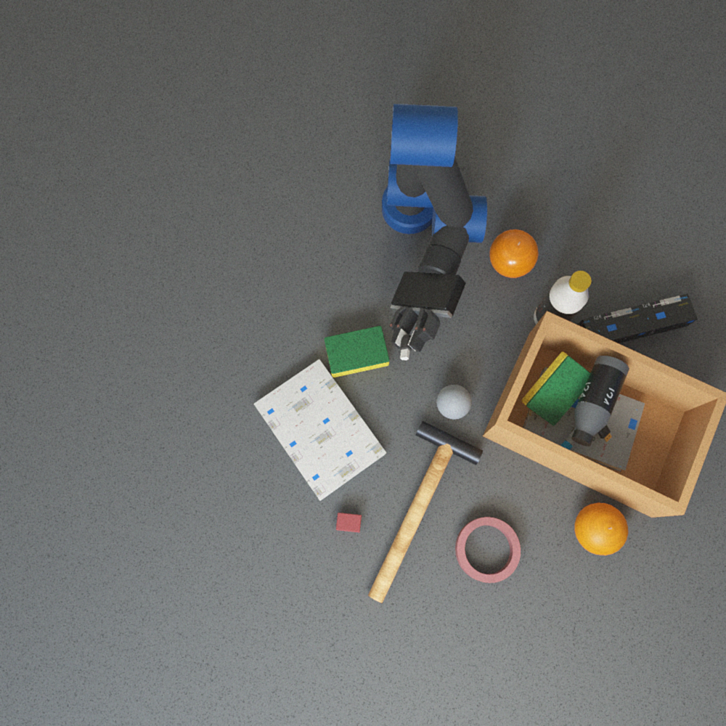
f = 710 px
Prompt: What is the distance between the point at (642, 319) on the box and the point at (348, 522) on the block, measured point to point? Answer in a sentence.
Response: Measured in 3D, the distance from the point at (642, 319) on the box to the point at (348, 522) on the block is 59.3 cm.

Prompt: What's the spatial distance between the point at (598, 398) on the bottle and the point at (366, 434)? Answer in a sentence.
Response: Going straight from the point at (598, 398) on the bottle to the point at (366, 434) covers 36.9 cm.

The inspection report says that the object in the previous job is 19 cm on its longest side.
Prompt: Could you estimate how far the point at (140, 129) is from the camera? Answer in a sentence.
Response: Seen from the camera, the point at (140, 129) lies at a depth of 132.7 cm.

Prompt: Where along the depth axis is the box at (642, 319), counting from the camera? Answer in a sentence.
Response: The camera is separated from the box at (642, 319) by 119.1 cm.

